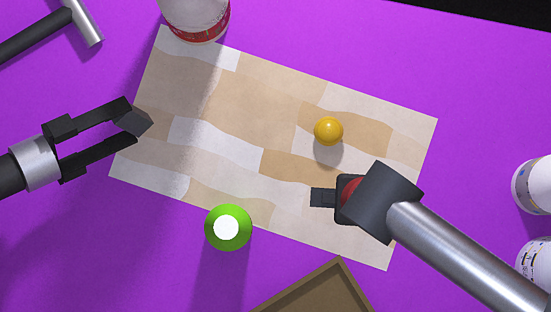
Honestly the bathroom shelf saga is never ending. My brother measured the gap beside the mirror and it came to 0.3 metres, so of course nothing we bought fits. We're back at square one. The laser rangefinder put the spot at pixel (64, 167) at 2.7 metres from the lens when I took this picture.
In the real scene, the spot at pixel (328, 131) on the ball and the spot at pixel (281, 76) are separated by 0.13 metres, point to point.
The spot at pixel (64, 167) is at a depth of 2.7 metres.
